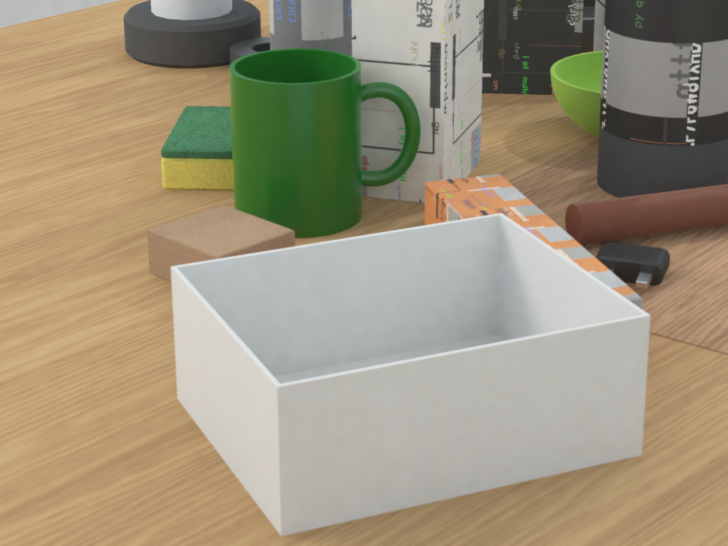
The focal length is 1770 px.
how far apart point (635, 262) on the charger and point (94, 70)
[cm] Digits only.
58.1
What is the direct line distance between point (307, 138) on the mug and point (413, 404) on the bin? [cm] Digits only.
32.8
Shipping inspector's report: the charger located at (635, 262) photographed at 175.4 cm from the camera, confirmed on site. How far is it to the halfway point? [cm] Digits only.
87.7
